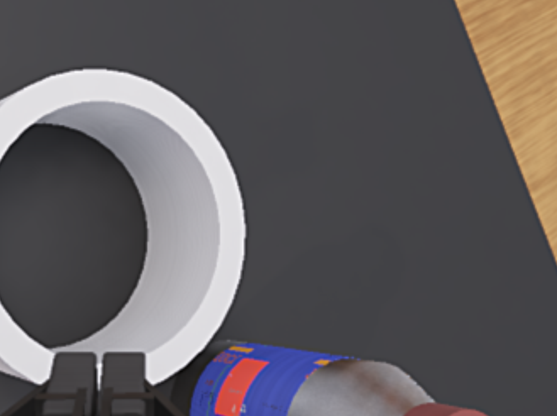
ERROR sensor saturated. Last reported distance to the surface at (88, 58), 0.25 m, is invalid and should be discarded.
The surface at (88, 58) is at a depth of 0.3 m.
